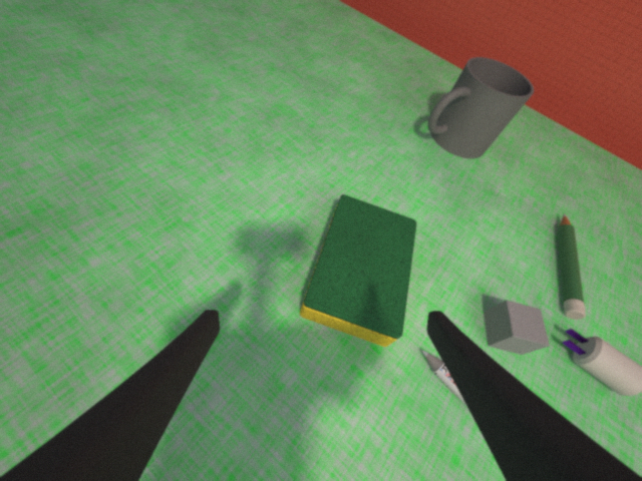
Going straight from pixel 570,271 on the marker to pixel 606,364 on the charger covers 3.7 inches.
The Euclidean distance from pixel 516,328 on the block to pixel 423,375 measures 3.1 inches.
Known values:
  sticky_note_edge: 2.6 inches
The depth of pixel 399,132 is 15.5 inches.
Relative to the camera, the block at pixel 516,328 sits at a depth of 9.1 inches.
